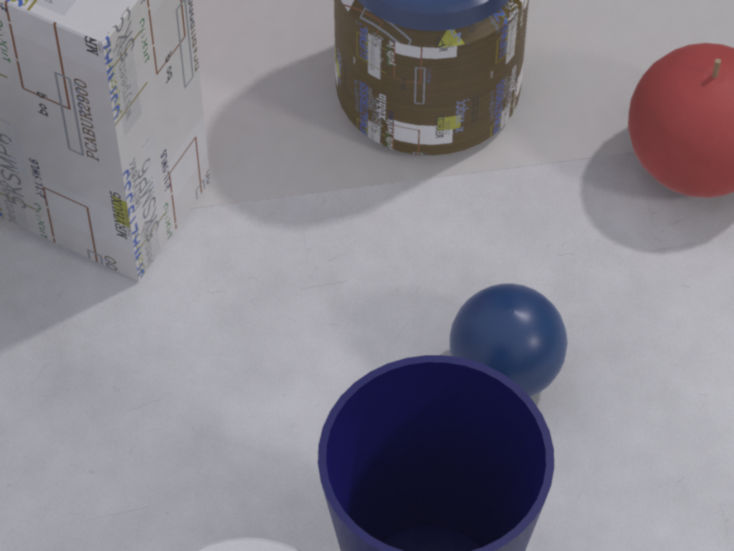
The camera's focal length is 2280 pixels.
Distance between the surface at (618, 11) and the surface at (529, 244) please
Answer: Roughly 5.5 in.
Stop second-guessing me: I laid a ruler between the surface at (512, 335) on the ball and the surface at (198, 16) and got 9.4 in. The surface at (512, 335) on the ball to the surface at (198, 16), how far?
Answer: 9.4 in.
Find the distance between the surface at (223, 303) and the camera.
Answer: Roughly 36.8 in.
